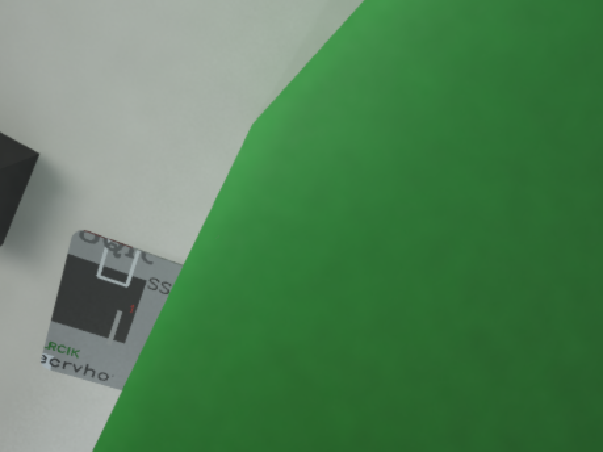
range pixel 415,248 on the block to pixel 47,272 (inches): 5
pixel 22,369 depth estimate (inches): 4.8
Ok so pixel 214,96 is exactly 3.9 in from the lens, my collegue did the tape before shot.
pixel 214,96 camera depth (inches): 3.9
